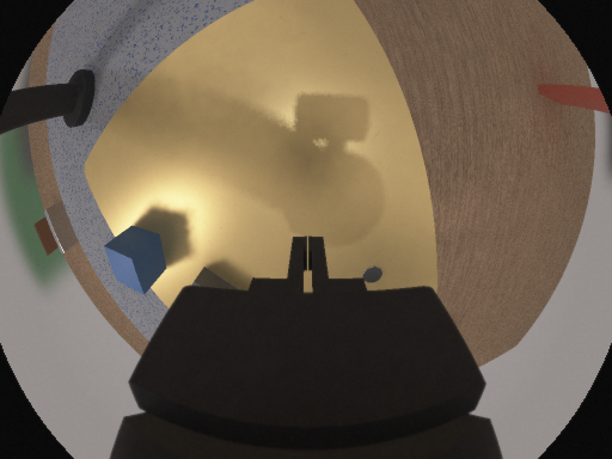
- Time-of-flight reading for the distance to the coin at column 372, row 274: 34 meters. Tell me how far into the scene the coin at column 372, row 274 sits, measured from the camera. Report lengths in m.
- Roughly 0.22 meters. The 34 meters figure must have the wrong number or unit.
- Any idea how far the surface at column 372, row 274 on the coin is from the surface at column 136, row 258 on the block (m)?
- About 0.27 meters.
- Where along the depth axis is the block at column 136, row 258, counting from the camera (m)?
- About 0.17 meters.
